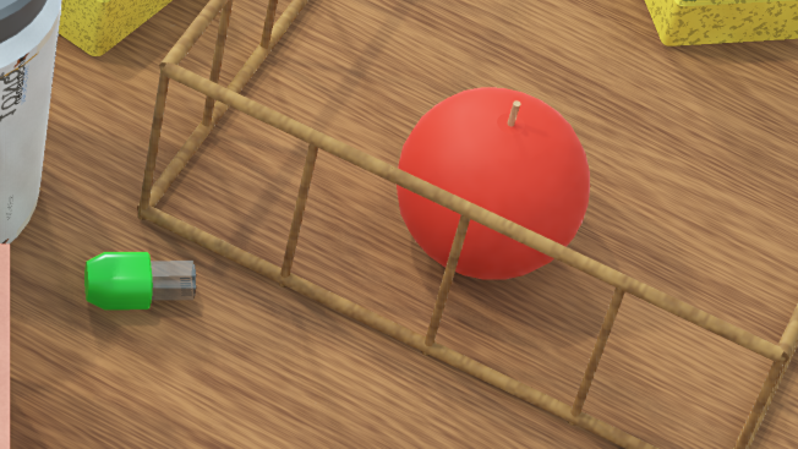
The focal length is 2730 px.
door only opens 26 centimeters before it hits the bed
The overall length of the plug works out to 3.7 centimeters.
